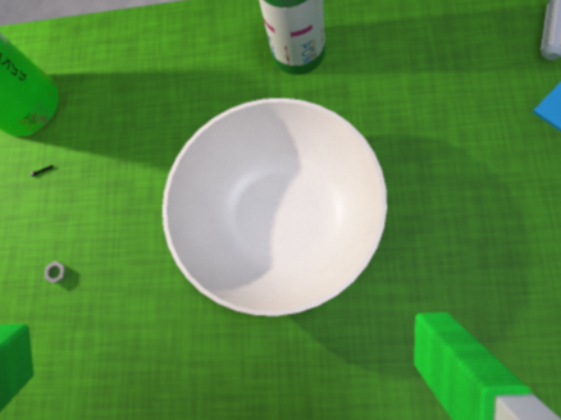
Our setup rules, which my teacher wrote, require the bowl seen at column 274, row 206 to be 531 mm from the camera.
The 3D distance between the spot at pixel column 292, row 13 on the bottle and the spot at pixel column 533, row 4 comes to 212 mm.
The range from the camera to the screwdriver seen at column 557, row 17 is 371 mm.
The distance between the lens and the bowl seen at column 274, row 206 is 370 mm.
